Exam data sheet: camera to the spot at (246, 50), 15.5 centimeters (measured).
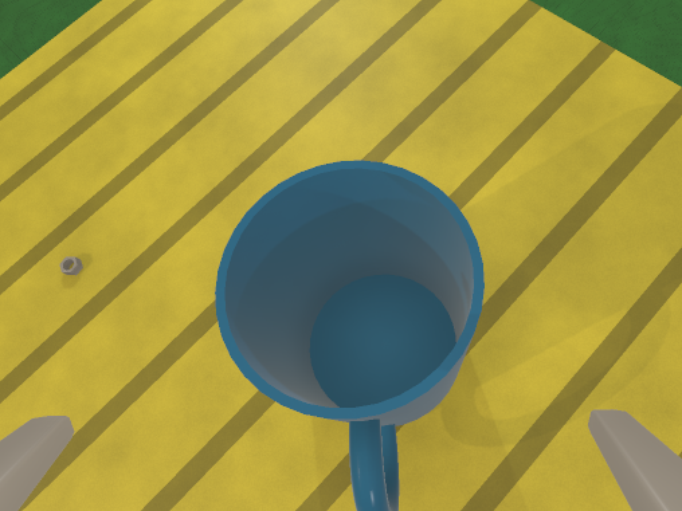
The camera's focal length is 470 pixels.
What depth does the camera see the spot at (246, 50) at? 15.5 centimeters
